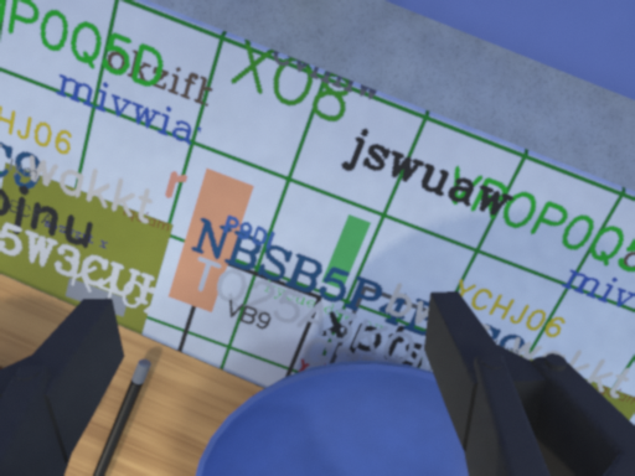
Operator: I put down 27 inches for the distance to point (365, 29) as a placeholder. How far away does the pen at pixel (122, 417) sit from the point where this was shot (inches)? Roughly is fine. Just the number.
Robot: 11
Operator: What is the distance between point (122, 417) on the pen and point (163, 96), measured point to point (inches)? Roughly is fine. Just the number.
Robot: 7
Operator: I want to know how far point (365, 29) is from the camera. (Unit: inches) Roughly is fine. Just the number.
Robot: 31
